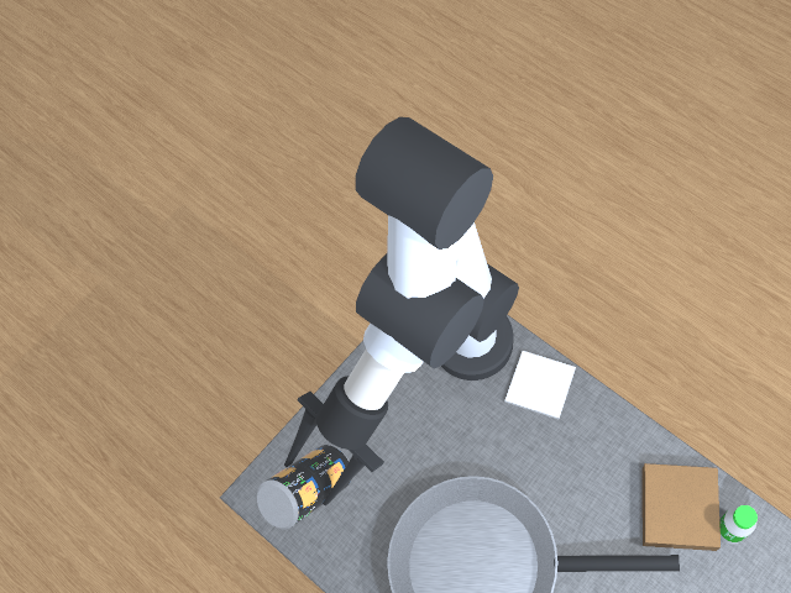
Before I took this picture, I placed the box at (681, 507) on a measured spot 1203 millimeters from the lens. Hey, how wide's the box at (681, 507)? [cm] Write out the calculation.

Distance = 120.3 cm (from the question)
Opposite edges: (643, 507), (718, 507)
Size in pixels = 718 - 643 = 75 px
Focal length ≈ 930 px
Real size = distance · size in pixels / focal length = 120.3 · 75 / 930 = 9.7 cm
